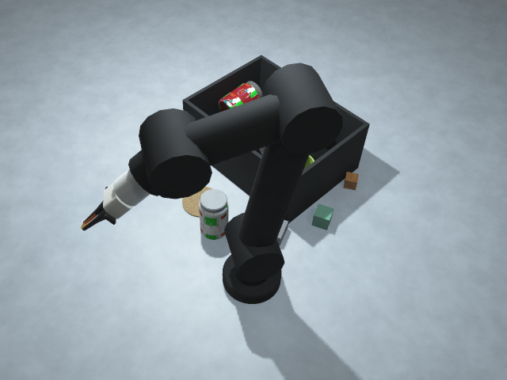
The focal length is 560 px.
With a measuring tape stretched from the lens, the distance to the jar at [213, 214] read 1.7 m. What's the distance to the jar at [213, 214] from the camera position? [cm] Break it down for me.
Depth = 170.0 cm, as given
So the depth is 170.0 cm.
